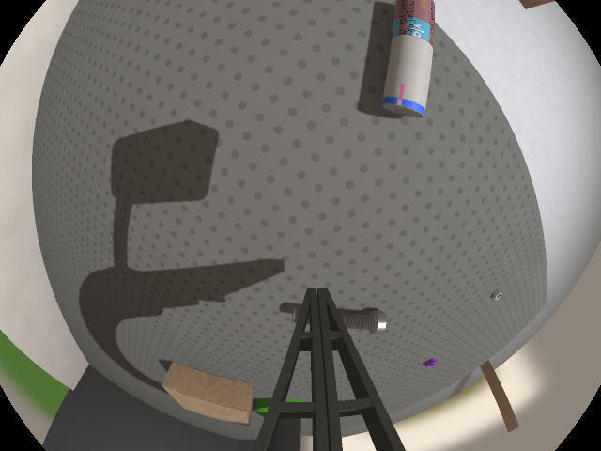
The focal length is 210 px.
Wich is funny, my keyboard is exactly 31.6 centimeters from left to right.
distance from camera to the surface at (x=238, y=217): 11.9 centimeters
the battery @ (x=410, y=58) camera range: 6.2 centimeters
